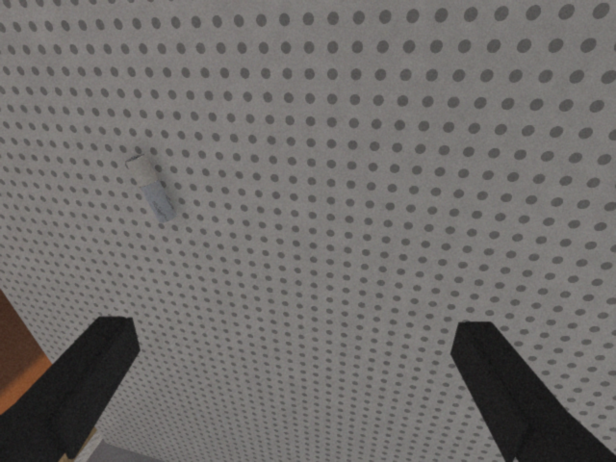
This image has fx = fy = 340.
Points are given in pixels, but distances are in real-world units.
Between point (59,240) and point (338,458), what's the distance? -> 392 mm
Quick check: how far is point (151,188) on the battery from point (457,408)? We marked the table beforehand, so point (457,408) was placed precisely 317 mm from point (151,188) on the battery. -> 317 mm
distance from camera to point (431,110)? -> 180 mm
